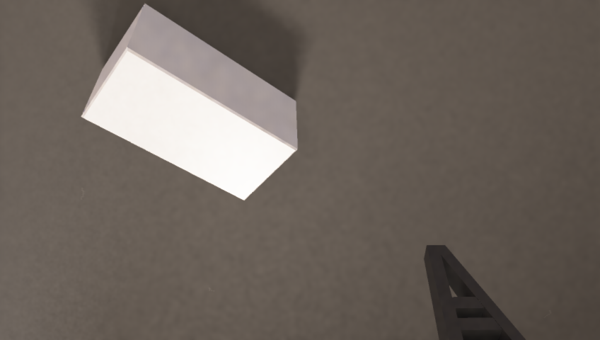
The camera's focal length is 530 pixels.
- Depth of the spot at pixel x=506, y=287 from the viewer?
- 211mm or so.
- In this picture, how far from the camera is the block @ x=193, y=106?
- Maybe 121mm.
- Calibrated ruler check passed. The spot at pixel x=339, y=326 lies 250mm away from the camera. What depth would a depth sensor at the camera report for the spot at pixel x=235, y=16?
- The depth is 142mm.
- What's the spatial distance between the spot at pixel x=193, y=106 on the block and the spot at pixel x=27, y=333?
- I get 176mm.
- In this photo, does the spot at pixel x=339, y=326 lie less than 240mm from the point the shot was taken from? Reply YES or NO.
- NO
